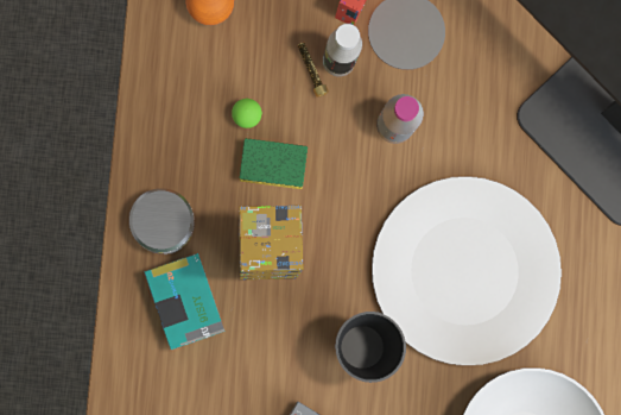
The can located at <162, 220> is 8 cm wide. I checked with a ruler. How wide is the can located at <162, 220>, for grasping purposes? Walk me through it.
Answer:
Real size = 8.0 cm (as stated)
No estimate is needed, so the answer is 8.0 cm.
